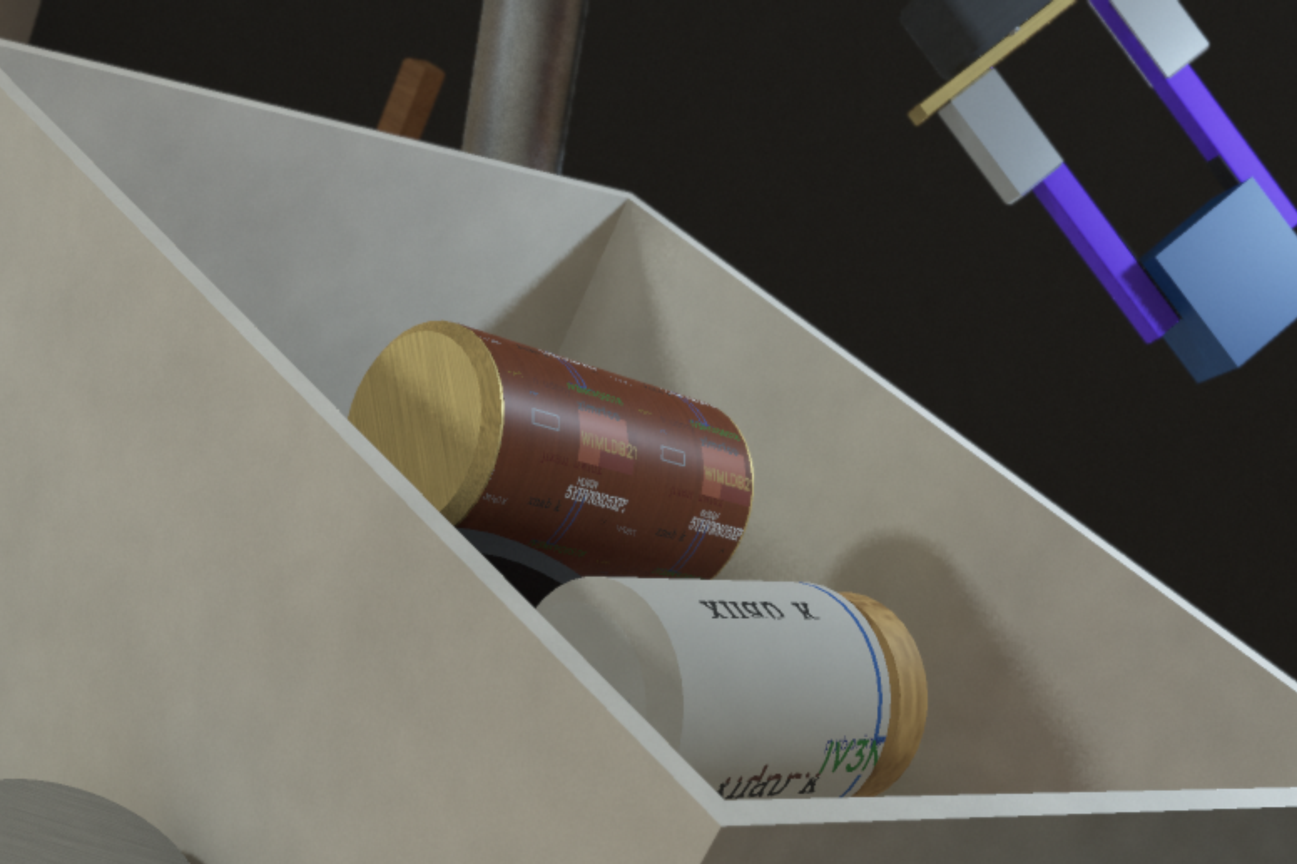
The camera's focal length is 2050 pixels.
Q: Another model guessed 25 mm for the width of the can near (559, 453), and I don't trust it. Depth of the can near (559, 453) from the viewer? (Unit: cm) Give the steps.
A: Real span ≈ 5.7 cm
Edge pixels: (524, 543), (581, 363)
Span in the image = √((581 − 524)² + (543 − 363)²) = 189 px
Depth = focal length × real span ÷ span in the image = 2050 × 5.7 ÷ 189 = 61.8 cm
